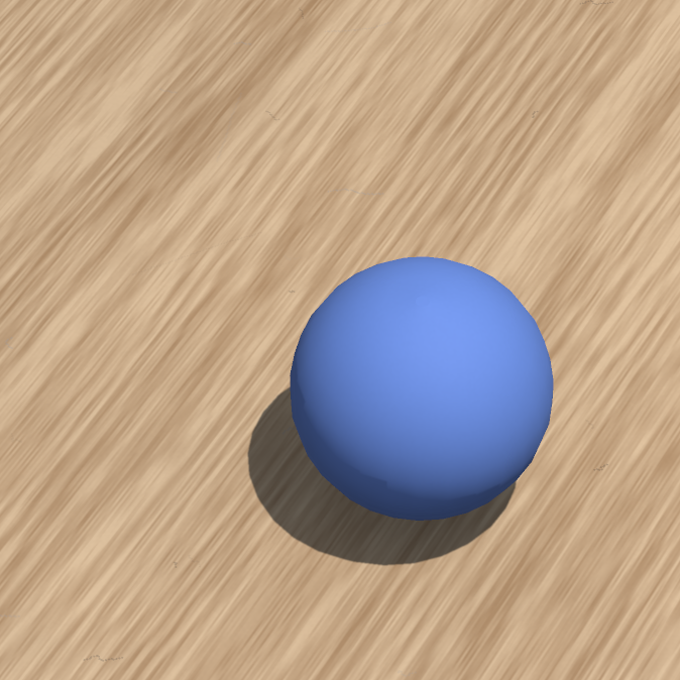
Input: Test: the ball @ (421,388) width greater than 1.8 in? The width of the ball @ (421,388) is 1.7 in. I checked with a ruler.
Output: no
